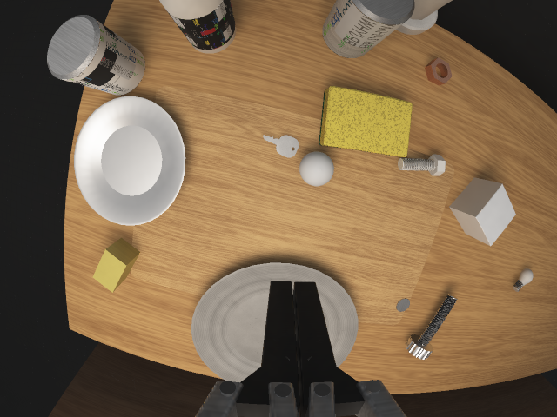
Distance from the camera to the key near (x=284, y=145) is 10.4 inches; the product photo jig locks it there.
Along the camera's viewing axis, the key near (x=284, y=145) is 10.4 inches out.
